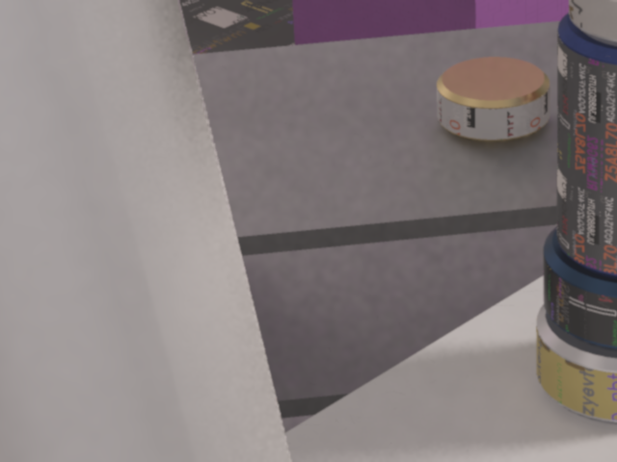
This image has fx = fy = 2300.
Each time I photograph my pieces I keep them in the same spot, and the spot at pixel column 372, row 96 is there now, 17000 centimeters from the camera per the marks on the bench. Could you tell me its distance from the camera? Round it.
It looks closer to 179 centimeters, so I'd double-check that 17000 centimeters.

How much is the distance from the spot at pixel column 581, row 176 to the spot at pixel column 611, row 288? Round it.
5 centimeters

